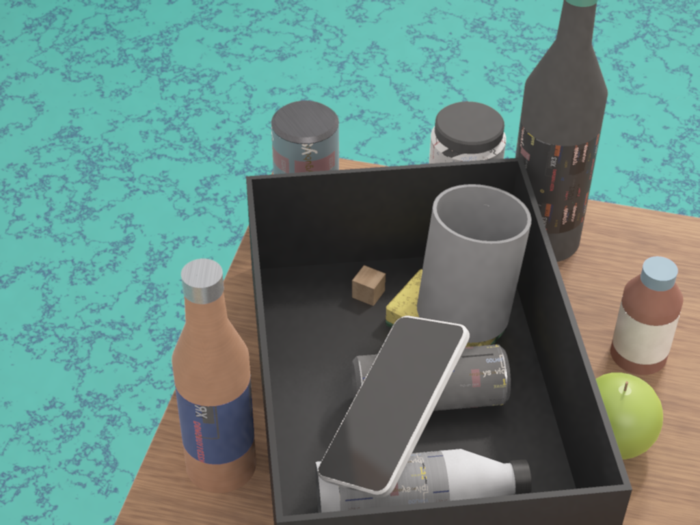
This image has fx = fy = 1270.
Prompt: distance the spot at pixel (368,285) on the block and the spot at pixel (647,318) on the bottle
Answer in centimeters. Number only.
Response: 26.1

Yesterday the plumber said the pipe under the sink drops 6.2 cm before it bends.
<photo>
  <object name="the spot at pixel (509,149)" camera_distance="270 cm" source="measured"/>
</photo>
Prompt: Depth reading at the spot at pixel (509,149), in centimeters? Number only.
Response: 270

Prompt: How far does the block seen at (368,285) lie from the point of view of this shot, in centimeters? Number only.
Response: 118.8

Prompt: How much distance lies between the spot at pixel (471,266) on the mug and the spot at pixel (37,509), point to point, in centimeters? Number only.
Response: 120.7

